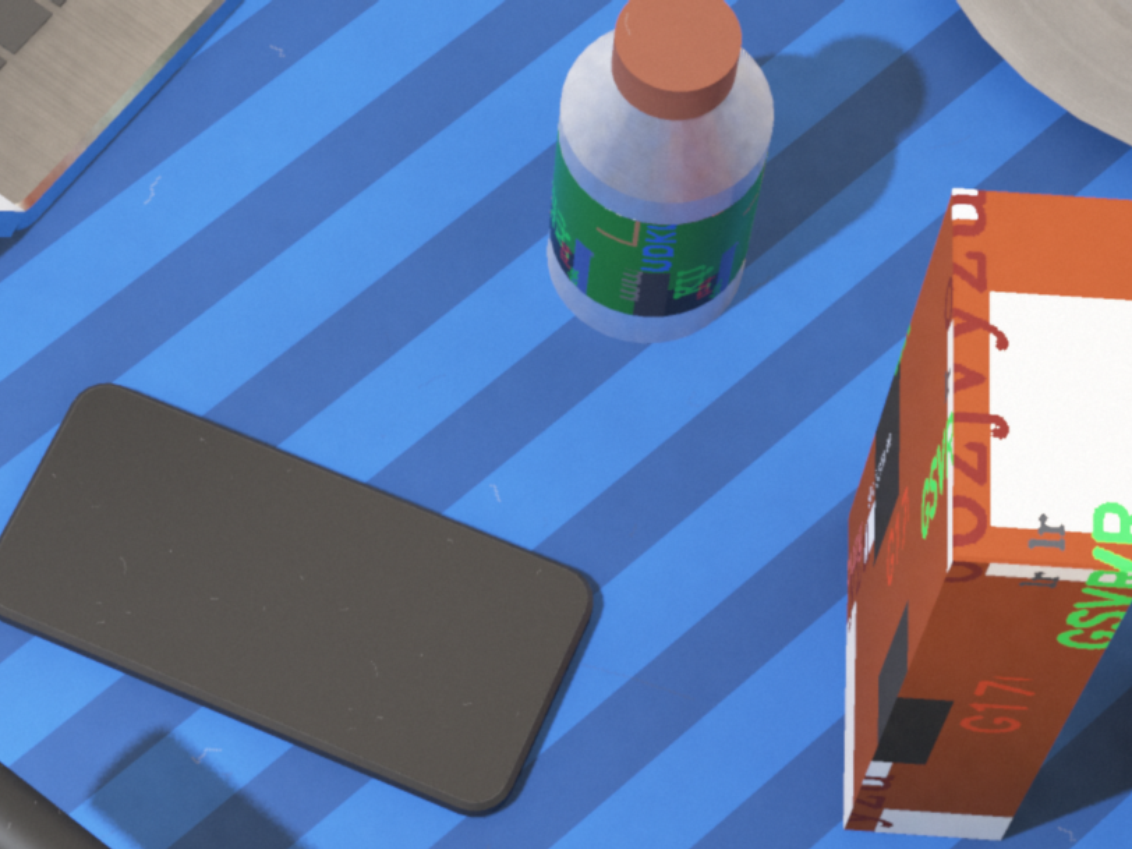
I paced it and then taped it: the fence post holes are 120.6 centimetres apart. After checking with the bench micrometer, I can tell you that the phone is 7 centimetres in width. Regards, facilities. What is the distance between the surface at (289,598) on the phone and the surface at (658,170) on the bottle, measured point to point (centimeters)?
14.1 centimetres

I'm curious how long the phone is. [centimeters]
14.4 centimetres

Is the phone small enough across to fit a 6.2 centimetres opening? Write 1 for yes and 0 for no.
0

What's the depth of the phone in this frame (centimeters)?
80.4 centimetres

